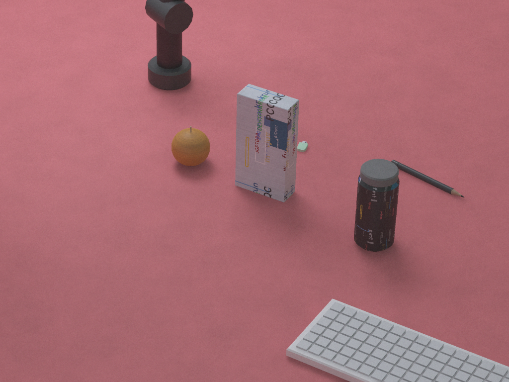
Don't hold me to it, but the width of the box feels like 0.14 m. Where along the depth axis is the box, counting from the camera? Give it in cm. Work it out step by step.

Real size ≈ 9.5 cm
Endpoints: (236, 141), (296, 144)
Size in the image = √((296 − 236)² + (144 − 141)²) = 60 px
Focal length ≈ 1590 px
Depth = focal length × real size / size in the image = 1590 × 9.5 / 60 = 251.8 cm
